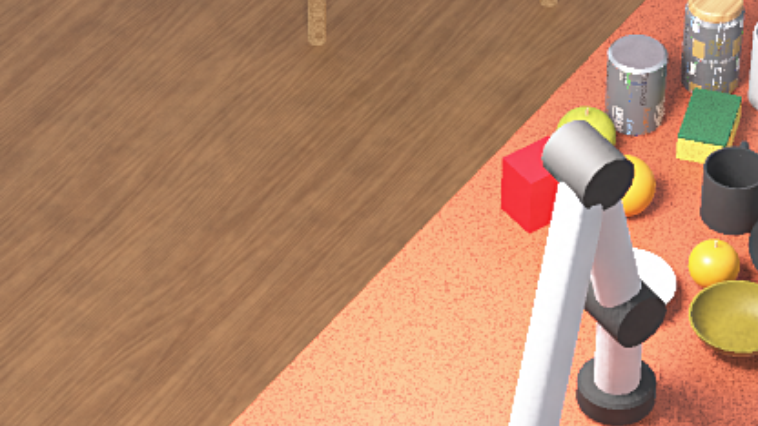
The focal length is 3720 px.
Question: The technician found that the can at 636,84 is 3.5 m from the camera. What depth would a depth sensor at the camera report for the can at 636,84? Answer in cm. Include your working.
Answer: Distance from the camera ~ 350.0 cm (as stated)
Answer: 350.0 cm
